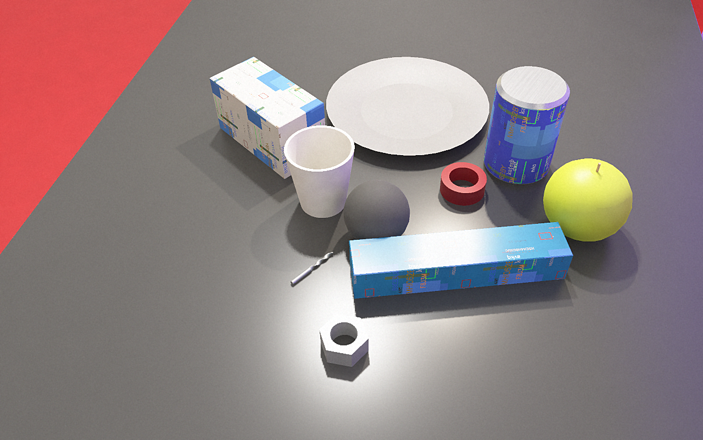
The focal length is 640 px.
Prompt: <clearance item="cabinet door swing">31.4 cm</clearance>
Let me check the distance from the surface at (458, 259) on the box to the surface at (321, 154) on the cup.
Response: 19.5 cm

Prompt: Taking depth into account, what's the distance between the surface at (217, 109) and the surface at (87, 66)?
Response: 167.5 cm

